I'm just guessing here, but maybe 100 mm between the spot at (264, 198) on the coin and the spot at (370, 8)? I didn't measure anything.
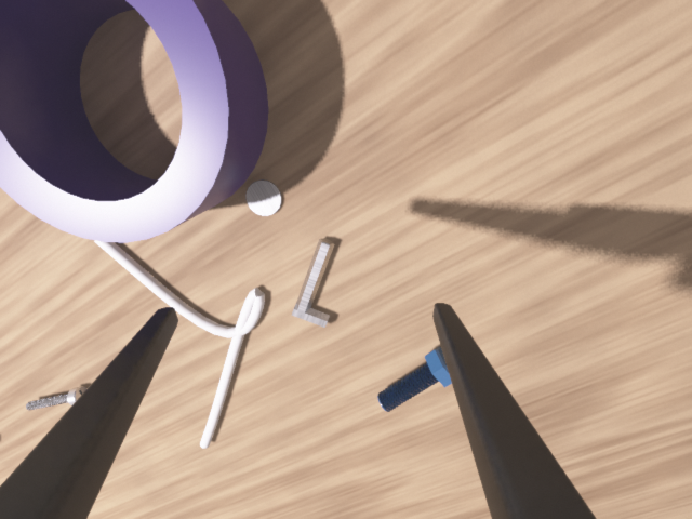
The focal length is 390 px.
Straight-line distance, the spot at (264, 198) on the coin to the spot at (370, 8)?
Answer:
Straight line: 96 mm.
